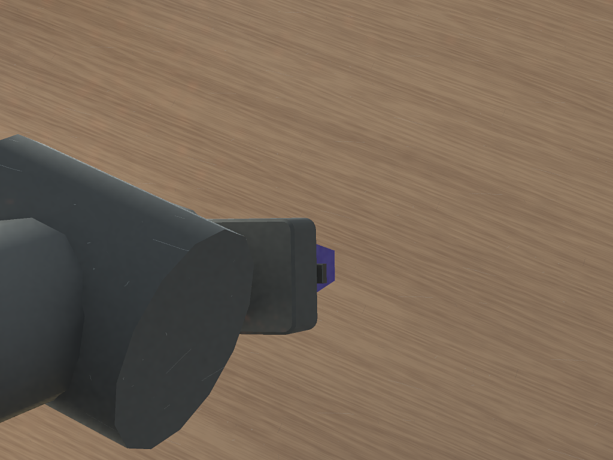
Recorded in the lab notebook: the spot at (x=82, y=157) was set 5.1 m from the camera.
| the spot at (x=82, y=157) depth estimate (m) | 5.1 |
